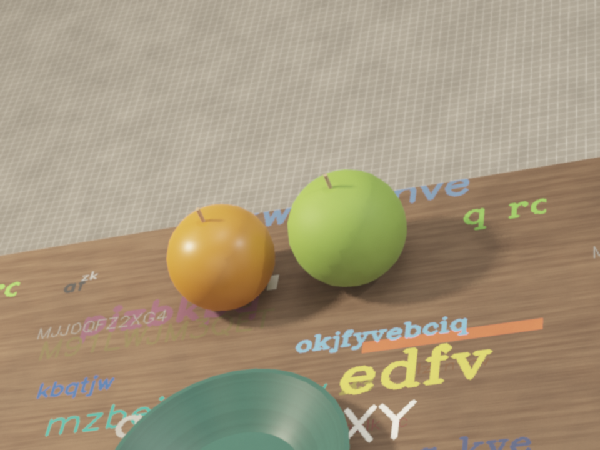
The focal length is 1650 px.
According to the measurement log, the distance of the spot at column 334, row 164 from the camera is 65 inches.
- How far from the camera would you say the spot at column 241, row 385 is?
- 28 inches
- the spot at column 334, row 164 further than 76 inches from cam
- No
